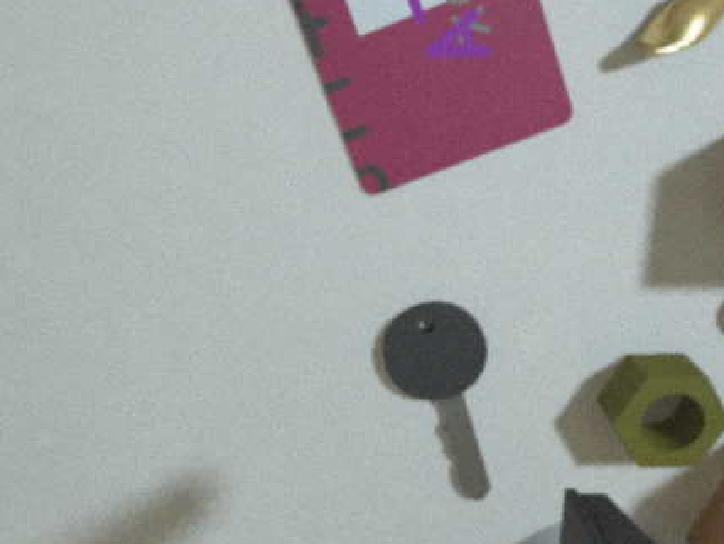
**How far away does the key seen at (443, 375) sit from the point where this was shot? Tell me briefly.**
I'd estimate 208 millimetres.

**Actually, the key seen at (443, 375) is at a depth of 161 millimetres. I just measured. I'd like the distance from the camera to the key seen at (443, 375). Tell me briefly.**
The depth is 161 millimetres.

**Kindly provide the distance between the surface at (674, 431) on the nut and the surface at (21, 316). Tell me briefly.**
Straight line: 135 millimetres.

